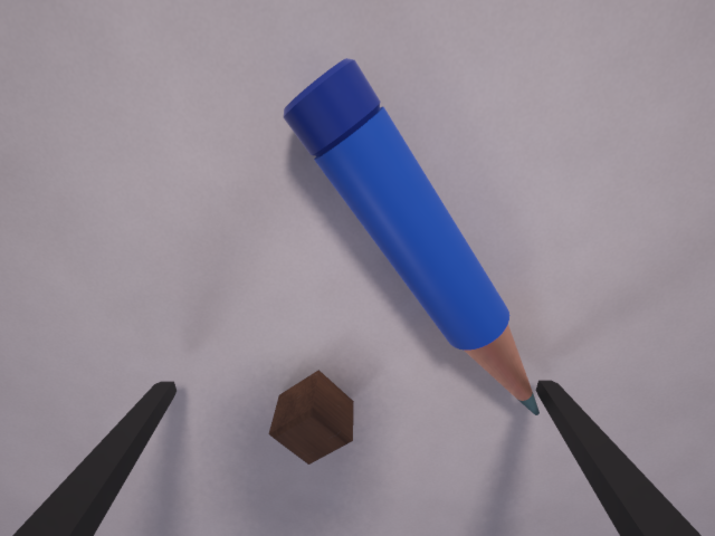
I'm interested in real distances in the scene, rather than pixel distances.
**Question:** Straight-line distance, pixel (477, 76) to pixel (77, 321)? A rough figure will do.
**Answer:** Approximately 5 inches.

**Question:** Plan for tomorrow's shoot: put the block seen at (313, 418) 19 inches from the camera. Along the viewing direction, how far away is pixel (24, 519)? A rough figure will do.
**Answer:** Approximately 6 inches.

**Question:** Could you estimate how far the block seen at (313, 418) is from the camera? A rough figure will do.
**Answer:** Approximately 4 inches.

